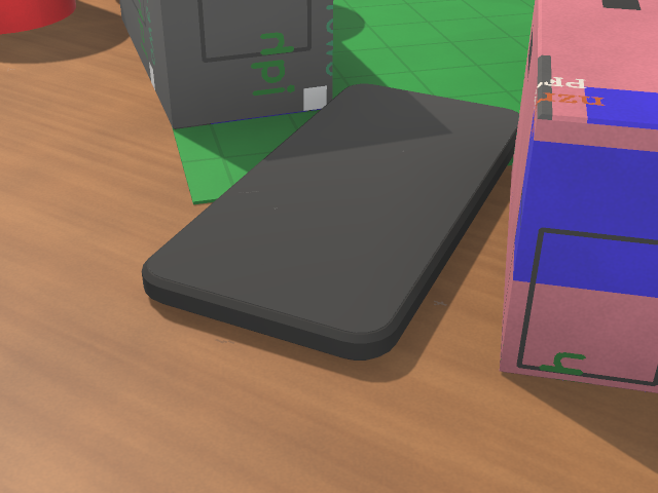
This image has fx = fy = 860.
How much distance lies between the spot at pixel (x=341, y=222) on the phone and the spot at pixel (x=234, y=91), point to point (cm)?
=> Roughly 9.4 centimetres.
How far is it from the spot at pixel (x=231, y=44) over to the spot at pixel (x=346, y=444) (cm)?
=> Roughly 17 centimetres.
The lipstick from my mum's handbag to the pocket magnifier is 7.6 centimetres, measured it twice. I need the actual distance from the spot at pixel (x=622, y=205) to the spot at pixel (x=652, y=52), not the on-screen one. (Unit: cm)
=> Roughly 4.6 centimetres.
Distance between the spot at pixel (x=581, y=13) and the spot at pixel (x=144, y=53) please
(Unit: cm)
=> Roughly 19.6 centimetres.
